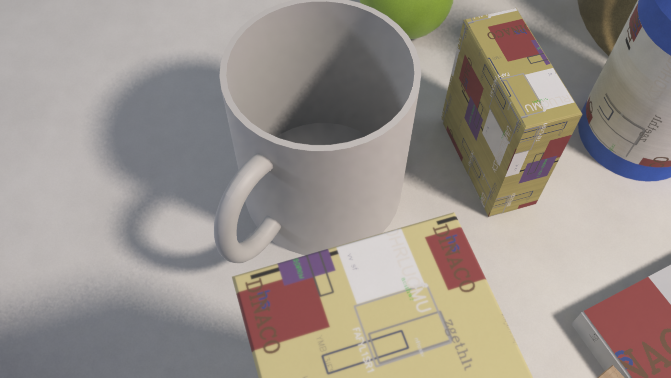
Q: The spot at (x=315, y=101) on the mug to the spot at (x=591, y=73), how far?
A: Measured point to point, the spot at (x=315, y=101) on the mug and the spot at (x=591, y=73) are 182 mm apart.
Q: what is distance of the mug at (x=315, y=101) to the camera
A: Measured from the camera, the mug at (x=315, y=101) is 388 mm away.
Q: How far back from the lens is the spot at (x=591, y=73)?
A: In camera coordinates, the spot at (x=591, y=73) has a depth of 432 mm.
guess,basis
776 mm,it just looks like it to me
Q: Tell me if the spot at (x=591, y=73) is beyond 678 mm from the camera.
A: No.
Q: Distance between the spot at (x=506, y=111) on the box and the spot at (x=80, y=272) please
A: Straight-line distance, the spot at (x=506, y=111) on the box to the spot at (x=80, y=272): 234 mm.
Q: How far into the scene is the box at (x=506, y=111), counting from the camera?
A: In camera coordinates, the box at (x=506, y=111) has a depth of 319 mm.
